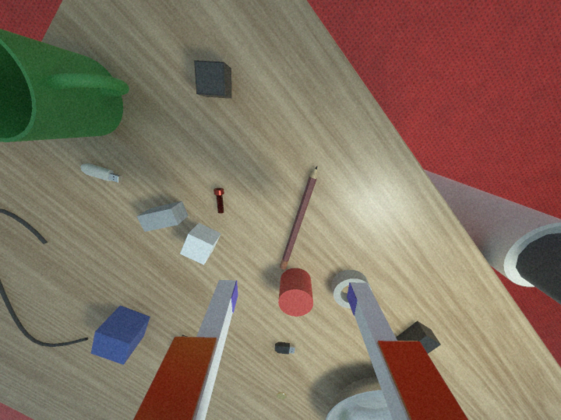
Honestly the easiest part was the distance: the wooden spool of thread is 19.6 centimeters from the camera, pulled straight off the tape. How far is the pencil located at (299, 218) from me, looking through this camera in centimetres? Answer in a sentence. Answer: The depth at the pencil located at (299, 218) is 27.4 centimeters.
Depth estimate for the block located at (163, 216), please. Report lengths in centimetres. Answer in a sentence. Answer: The distance from the camera to the block located at (163, 216) is 26.3 centimeters.
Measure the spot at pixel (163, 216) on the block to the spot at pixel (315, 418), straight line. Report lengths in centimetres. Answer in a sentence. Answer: Between the spot at pixel (163, 216) on the block and the spot at pixel (315, 418), the distance is 49.6 centimeters.
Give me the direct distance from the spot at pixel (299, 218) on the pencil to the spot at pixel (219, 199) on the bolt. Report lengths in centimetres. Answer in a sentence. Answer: As the crow flies, the spot at pixel (299, 218) on the pencil to the spot at pixel (219, 199) on the bolt is 10.2 centimeters.
